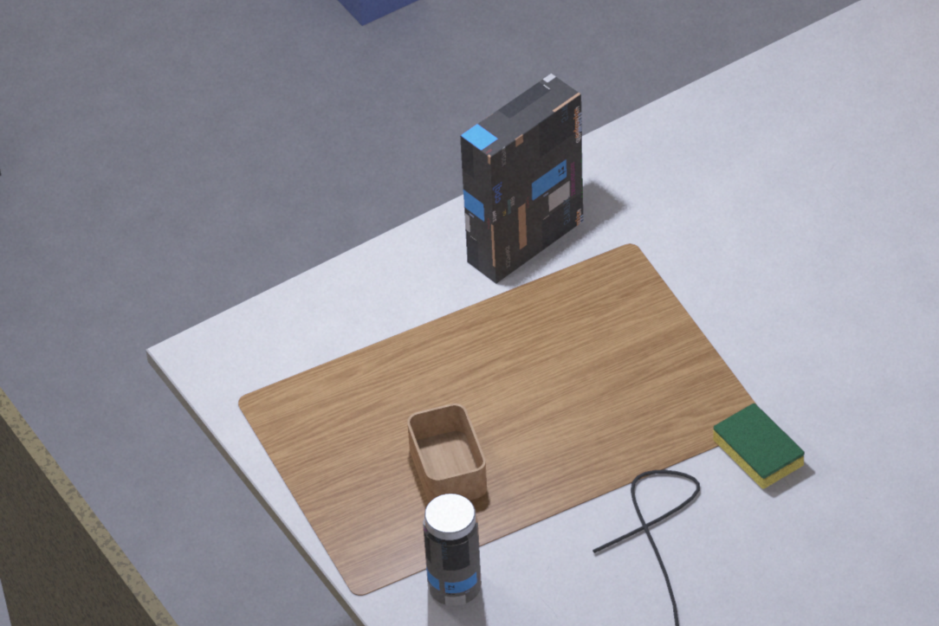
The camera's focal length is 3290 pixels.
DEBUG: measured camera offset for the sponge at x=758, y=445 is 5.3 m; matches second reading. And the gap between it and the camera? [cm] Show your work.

Distance from the camera = 530.0 cm (your figure)
There's nothing to calculate: the depth is 530.0 cm.
